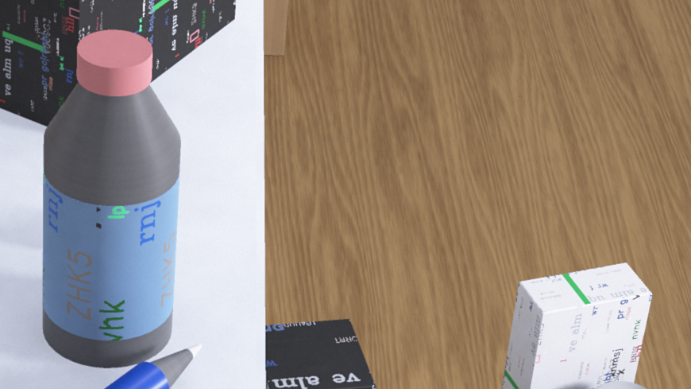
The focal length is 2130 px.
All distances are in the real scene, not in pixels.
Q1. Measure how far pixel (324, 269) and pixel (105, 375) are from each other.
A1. 225.2 cm

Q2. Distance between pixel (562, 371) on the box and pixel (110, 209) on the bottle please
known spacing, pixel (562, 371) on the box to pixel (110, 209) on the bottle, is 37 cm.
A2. 37 cm

